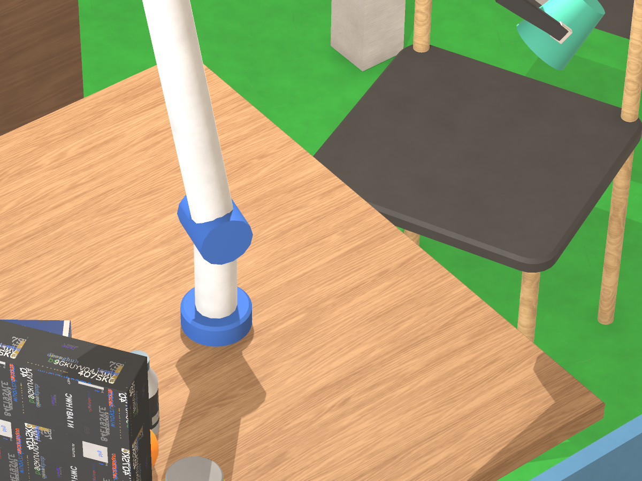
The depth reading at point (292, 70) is 520cm.
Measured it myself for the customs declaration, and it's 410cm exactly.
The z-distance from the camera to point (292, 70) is 410cm.
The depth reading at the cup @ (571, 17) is 262cm.
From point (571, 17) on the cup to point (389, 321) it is 36cm.
